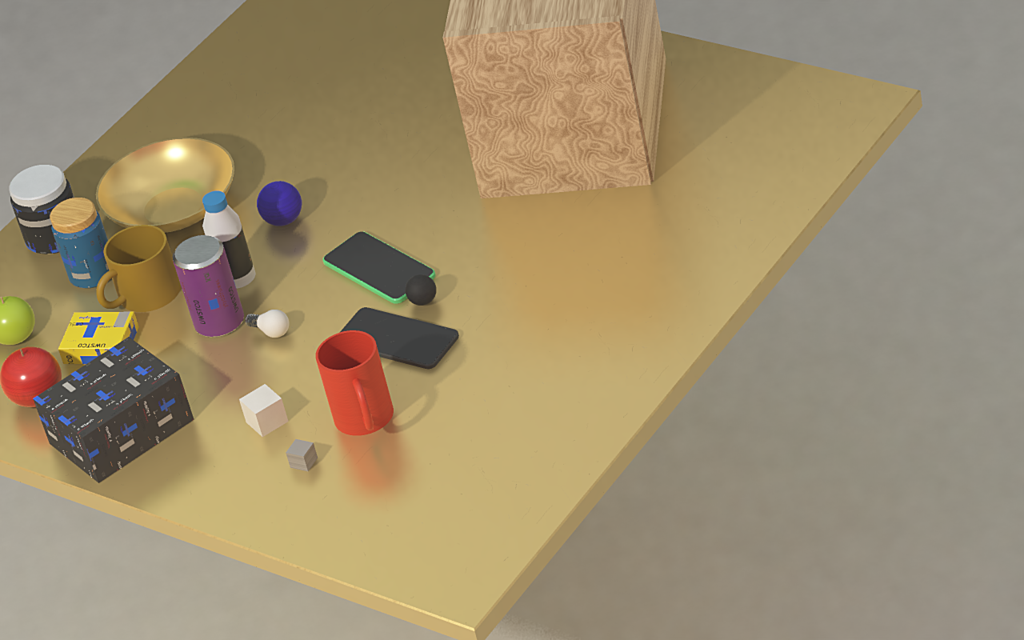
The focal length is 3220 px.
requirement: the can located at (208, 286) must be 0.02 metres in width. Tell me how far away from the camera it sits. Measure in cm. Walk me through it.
Actual size ≈ 6.5 cm
Endpoints: (184, 294), (233, 278)
Apparent size = √((233 - 184)² + (294 - 278)²) = 52 px
Distance from the camera = focal length × actual size / apparent size = 3220 × 6.5 / 52 = 402.5 cm
